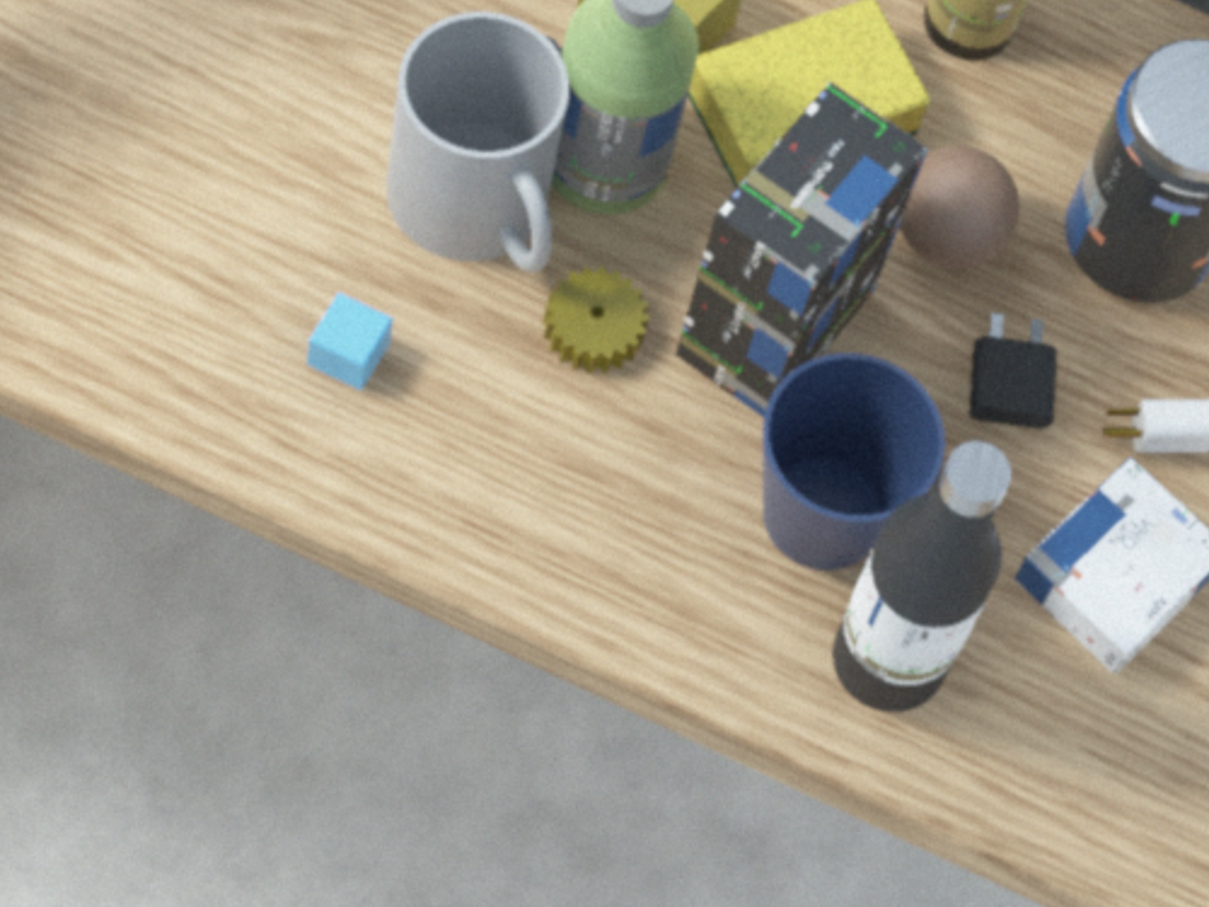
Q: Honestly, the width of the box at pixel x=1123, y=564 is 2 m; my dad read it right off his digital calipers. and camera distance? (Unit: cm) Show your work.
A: 2 m can't be right, so I'll go by the picture.
Physical size ≈ 9.0 cm
Opposite edges: (1062, 624), (1182, 504)
Size in pixels = √((1182 − 1062)² + (624 − 504)²) = 170 px
Focal length ≈ 3590 px
Depth = focal length × physical size ÷ size in pixels = 3590 × 9.0 ÷ 170 = 190.1 cm
